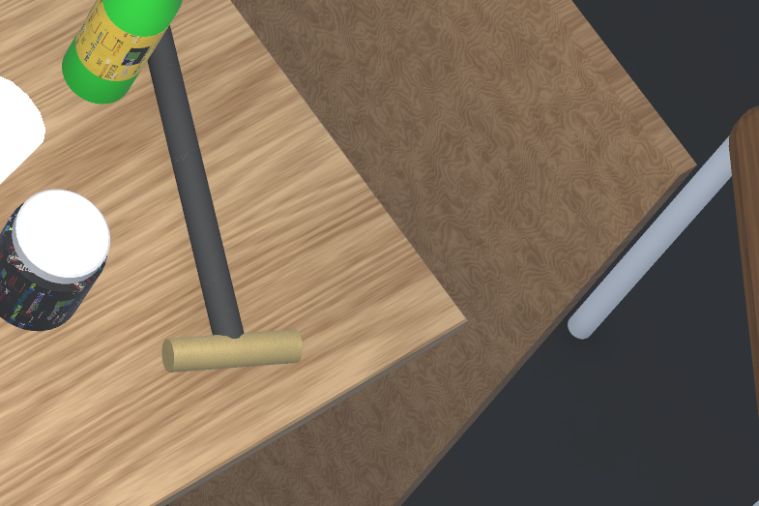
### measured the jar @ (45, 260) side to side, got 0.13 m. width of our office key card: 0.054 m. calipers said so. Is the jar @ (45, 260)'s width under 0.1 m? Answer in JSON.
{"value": false}

